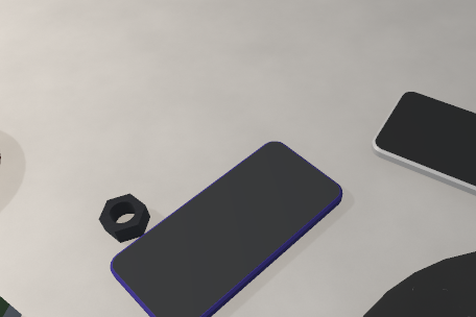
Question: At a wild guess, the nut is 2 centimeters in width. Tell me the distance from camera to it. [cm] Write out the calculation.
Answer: Physical span: about 2.9 cm
Edges: (102, 225), (148, 210)
Apparent span = sqrt((148 - 102)^2 + (225 - 210)^2) = 48 px
Focal length: about 490 px
Distance from the camera = focal length * physical span / apparent span = 490 * 2.9 / 48 = 29.6 cm
